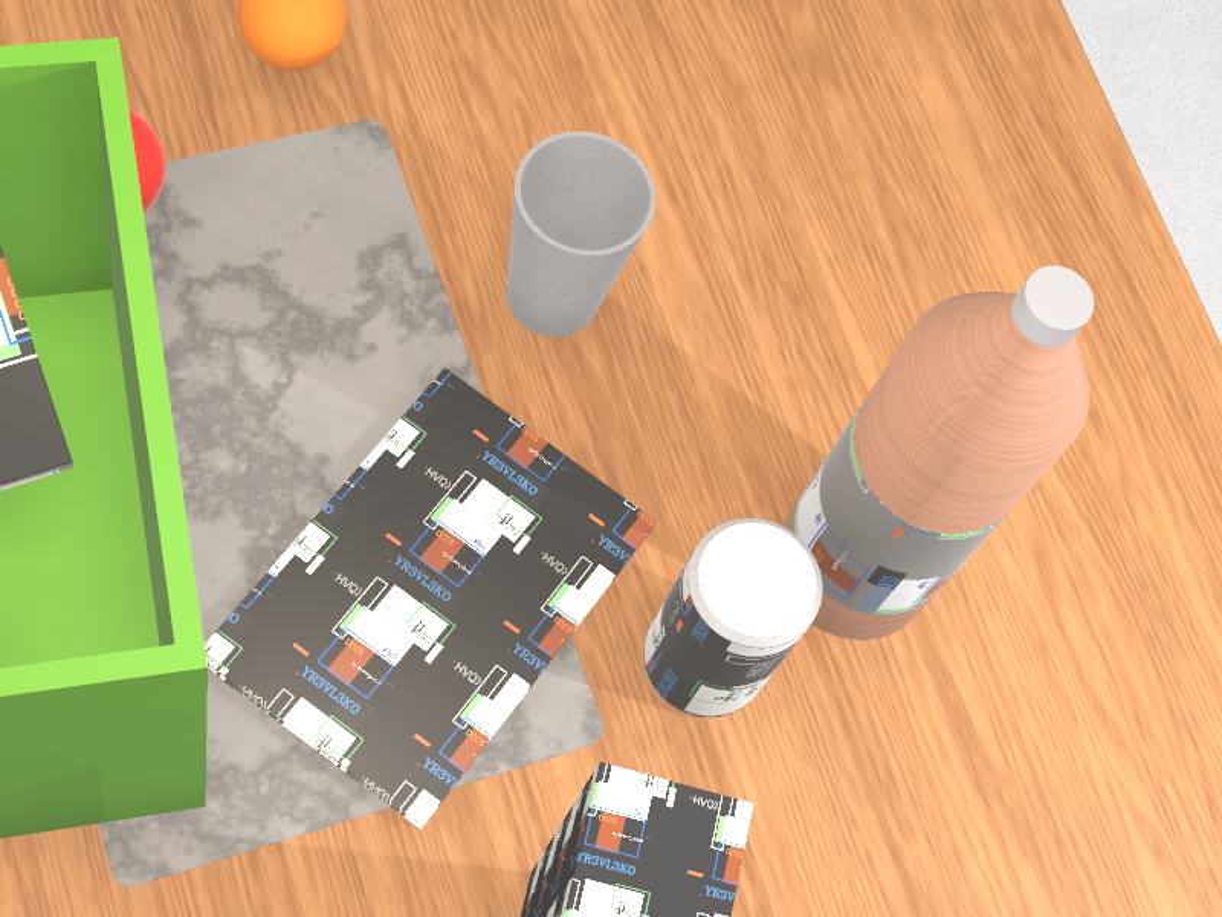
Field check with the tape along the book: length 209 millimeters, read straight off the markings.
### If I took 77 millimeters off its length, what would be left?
132 millimeters

